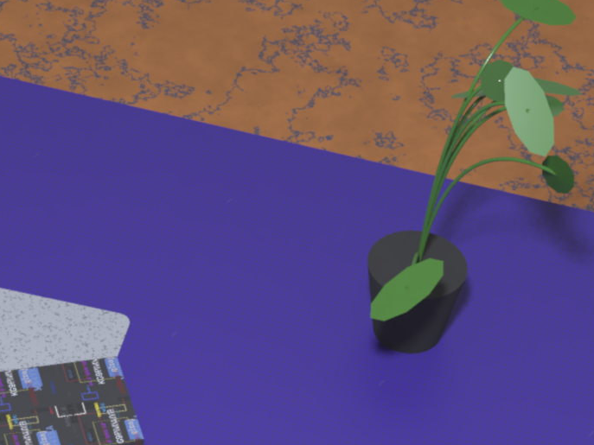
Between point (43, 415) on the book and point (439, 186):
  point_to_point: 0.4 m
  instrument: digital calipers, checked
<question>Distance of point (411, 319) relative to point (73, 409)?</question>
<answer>0.3 m</answer>
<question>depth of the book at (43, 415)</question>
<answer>2.6 m</answer>
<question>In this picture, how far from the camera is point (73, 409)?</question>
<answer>2.6 m</answer>
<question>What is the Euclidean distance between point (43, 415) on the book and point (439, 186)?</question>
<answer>0.4 m</answer>
